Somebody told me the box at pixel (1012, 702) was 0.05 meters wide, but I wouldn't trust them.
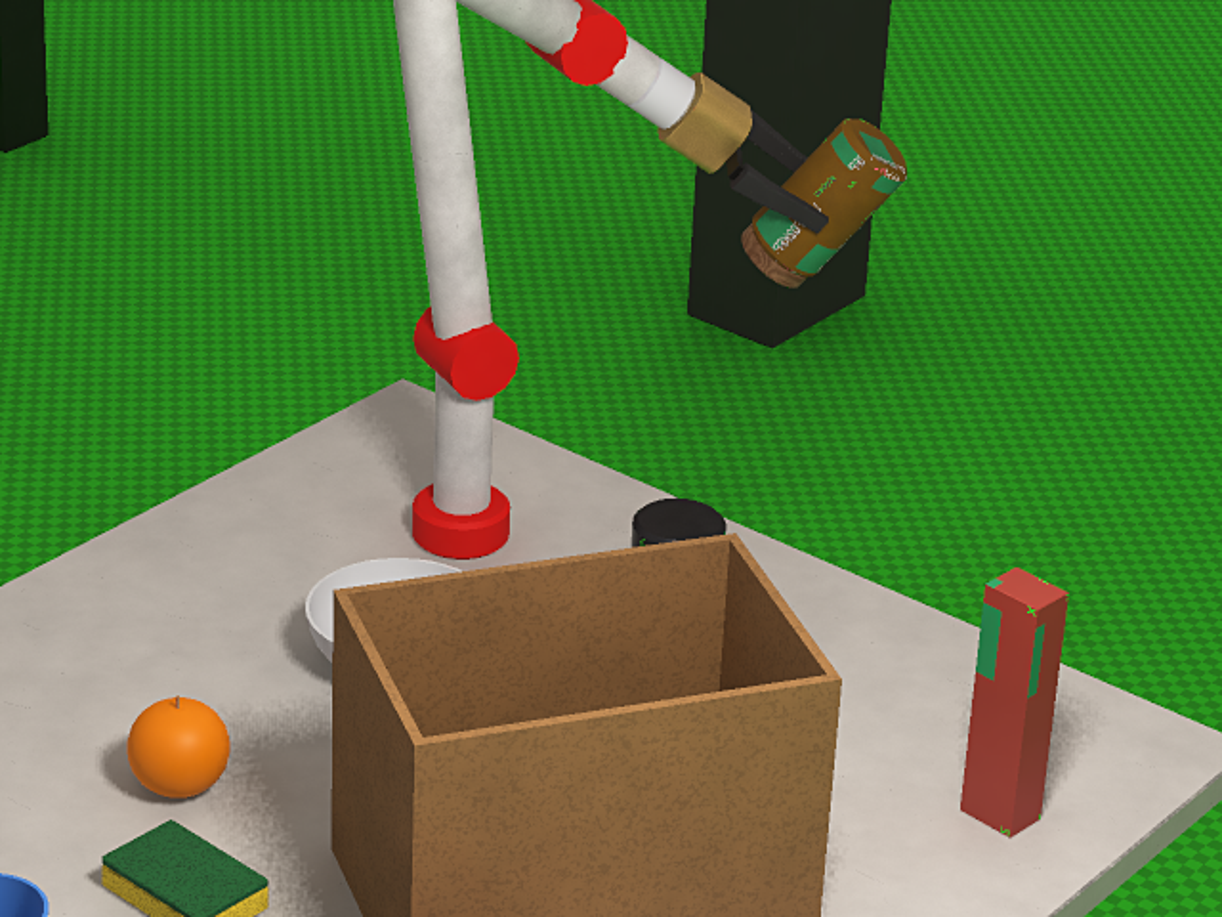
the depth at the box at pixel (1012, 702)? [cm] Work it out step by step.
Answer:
Real size ≈ 5.8 cm
Edges: (973, 697), (1052, 707)
Size in pixels = √((1052 - 973)² + (707 - 697)²) = 80 px
Focal length ≈ 3540 px
Distance from the camera = focal length · real size / size in pixels = 3540 · 5.8 / 80 = 256.6 cm
